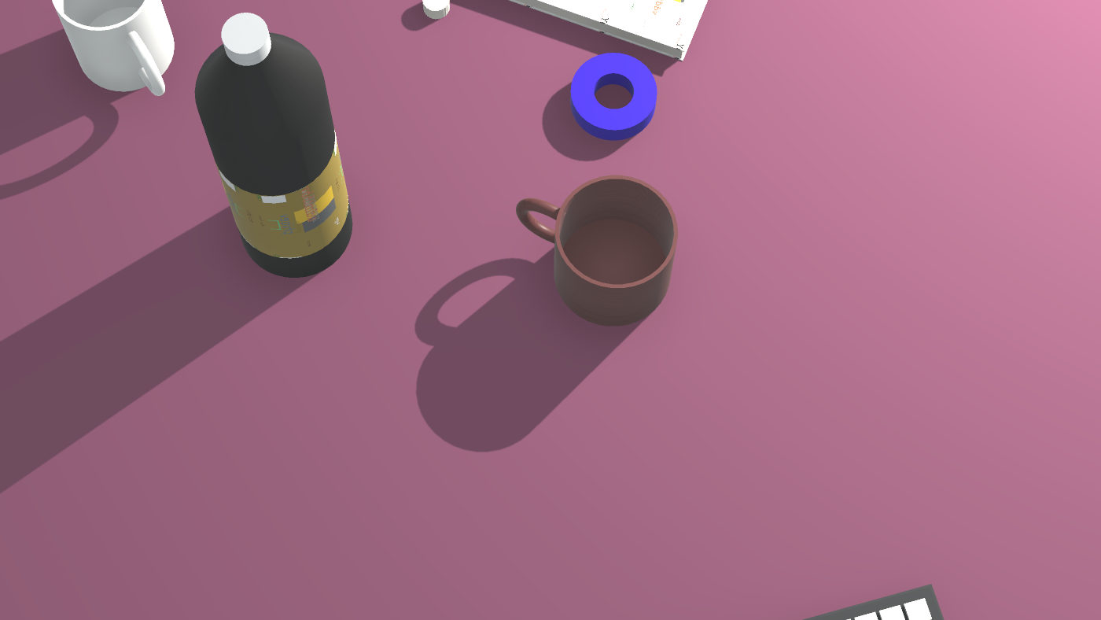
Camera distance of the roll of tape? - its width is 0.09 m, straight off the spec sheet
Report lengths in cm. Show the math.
Real size ≈ 9.0 cm, as given
Edges: (571, 92), (655, 100)
Size in pixels = √((655 - 571)² + (100 - 92)²) = 84 px
Focal length ≈ 2010 px
Depth = focal length · real size / size in pixels = 2010 · 9.0 / 84 = 215.4 cm
